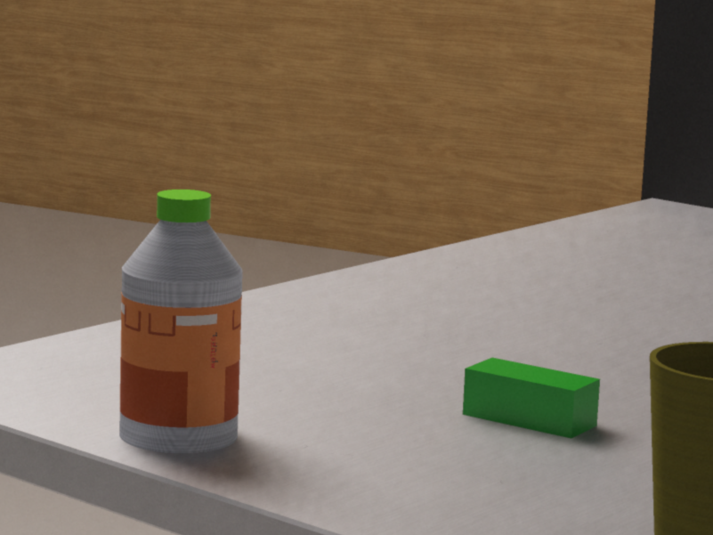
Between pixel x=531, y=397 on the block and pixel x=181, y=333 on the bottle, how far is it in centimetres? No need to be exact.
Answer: 22
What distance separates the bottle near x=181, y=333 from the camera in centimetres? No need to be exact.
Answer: 116
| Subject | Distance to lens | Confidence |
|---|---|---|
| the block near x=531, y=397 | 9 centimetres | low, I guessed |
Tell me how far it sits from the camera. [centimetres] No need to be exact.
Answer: 125
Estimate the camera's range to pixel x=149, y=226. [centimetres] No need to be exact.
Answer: 564
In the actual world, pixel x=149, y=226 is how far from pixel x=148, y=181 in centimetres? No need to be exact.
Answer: 12
